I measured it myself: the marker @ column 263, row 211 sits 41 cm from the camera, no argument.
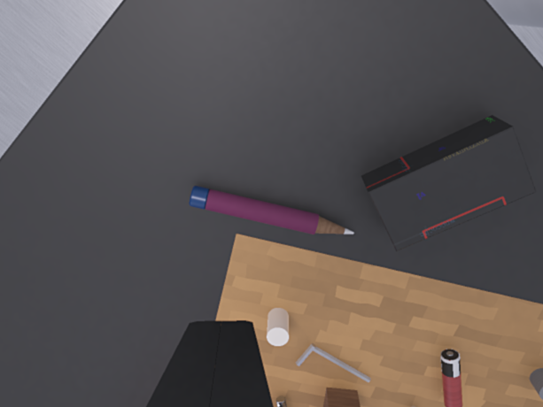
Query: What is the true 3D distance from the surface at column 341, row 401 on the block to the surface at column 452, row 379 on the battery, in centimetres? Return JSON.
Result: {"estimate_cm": 10}
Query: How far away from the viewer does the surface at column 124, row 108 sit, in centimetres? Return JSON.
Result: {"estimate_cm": 40}
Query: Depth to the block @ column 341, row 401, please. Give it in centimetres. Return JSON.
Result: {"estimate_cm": 48}
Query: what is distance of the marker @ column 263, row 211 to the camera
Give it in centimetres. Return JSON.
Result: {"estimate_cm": 41}
